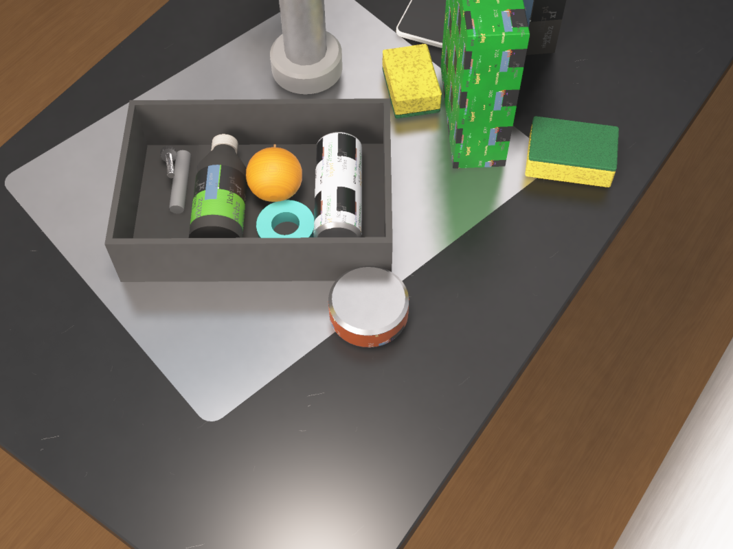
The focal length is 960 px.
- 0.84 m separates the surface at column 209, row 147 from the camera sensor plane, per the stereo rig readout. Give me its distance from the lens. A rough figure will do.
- It's 0.84 m.
